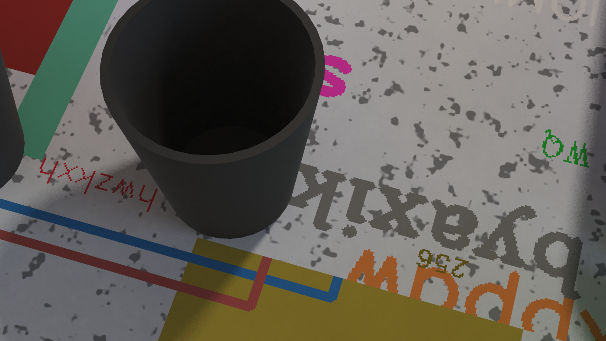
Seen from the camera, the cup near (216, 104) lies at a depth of 14.8 inches.
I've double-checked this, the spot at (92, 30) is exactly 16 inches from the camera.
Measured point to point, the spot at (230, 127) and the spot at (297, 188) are 1.4 inches apart.
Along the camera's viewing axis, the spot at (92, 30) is 16 inches out.
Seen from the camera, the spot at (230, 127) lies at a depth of 15 inches.
